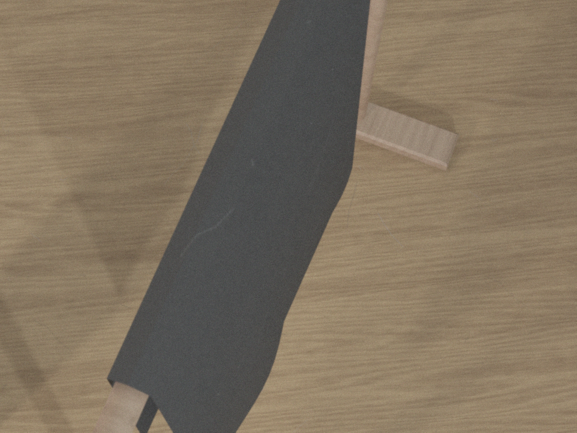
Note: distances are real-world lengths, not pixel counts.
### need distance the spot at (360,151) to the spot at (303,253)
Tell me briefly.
About 204mm.

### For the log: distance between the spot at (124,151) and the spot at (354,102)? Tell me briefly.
Around 277mm.

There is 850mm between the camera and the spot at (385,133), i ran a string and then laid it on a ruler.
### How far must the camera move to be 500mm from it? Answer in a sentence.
It works out to 350mm.

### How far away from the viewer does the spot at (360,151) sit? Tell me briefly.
858mm from the camera.

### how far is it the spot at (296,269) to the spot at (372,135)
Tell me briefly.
214mm

